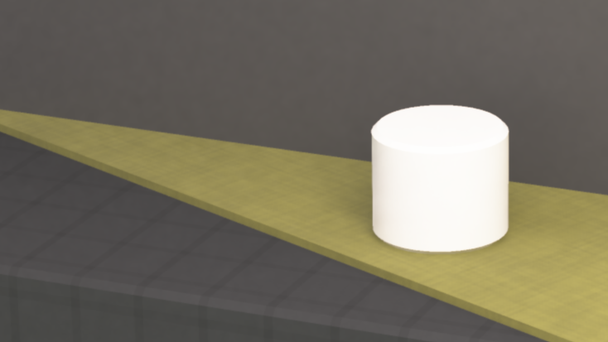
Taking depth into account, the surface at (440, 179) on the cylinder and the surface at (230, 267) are 0.063 m apart.
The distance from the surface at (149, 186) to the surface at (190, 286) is 0.079 m.
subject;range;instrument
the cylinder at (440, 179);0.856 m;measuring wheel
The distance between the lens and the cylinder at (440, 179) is 0.856 m.
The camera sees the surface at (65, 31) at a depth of 0.969 m.
